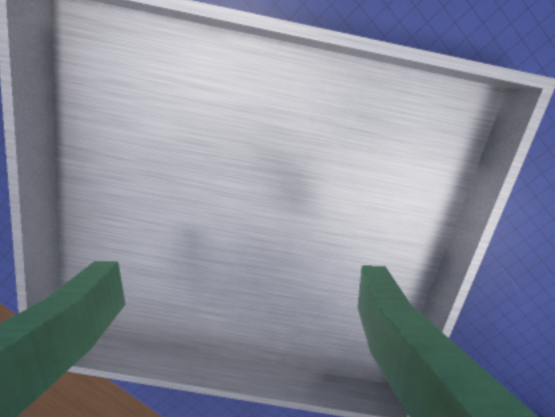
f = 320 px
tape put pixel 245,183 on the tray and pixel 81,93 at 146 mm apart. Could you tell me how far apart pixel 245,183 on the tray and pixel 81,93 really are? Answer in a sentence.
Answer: It's 146 mm, as stated.
